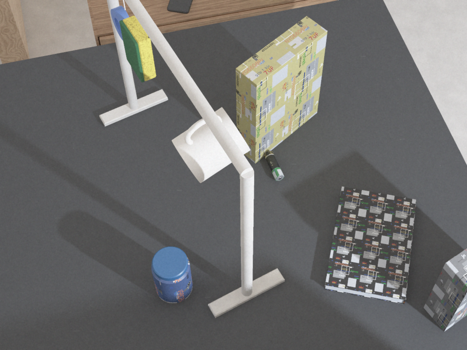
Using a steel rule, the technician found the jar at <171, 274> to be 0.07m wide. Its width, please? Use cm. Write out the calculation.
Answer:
Real size ≈ 7.0 cm (as stated)
Answer: 7.0 cm
